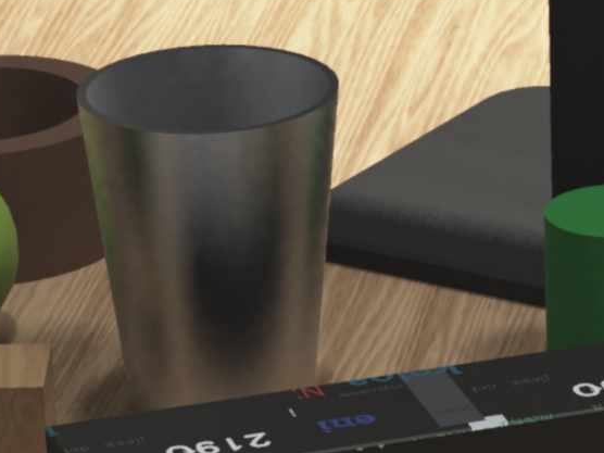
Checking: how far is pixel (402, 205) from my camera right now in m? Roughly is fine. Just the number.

1.6

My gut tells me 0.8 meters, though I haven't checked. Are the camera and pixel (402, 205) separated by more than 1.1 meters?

Yes.

